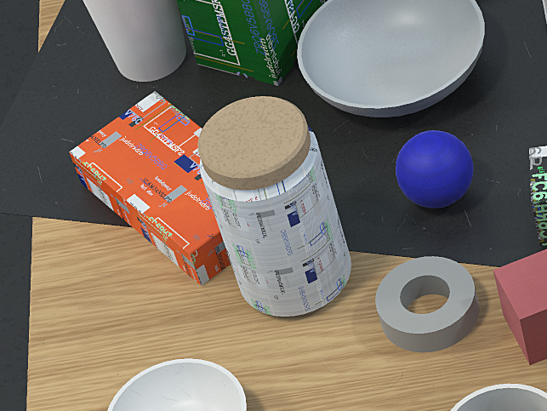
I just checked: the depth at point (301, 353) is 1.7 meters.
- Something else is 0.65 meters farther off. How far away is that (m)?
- 2.35 meters
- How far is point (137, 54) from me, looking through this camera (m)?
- Roughly 1.88 meters
